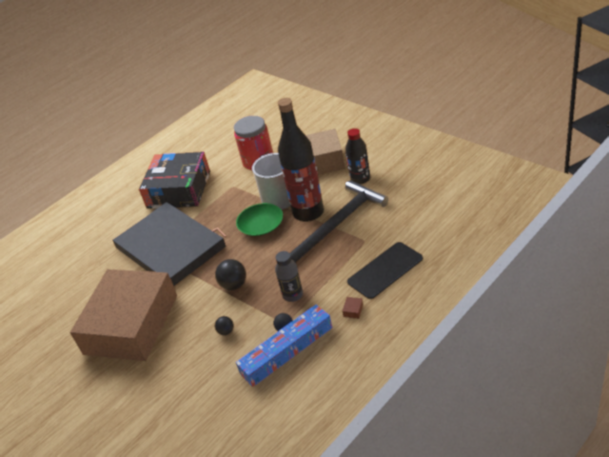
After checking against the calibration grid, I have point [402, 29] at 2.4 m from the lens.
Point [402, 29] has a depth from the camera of 2.4 m.
